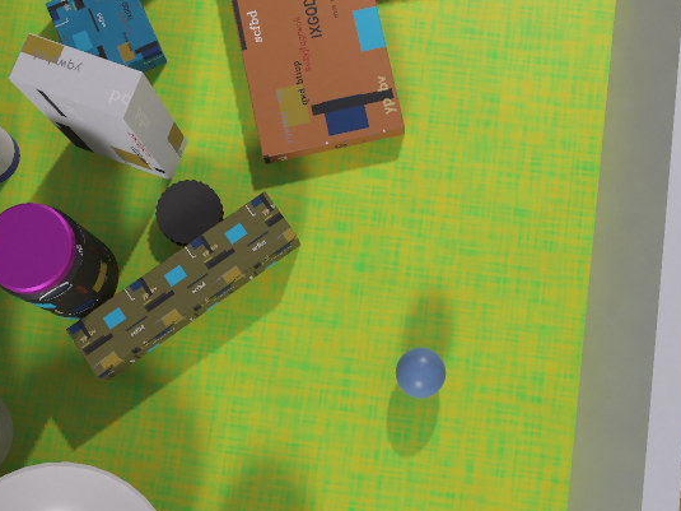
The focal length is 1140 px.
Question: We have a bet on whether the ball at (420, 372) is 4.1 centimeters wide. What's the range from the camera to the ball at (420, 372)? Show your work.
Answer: Actual span ≈ 3.8 cm
Edge pixels: (396, 373), (444, 373)
Span in the image = 444 - 396 = 48 px
Depth = focal length * actual span / span in the image = 1140 * 3.8 / 48 = 90.2 cm
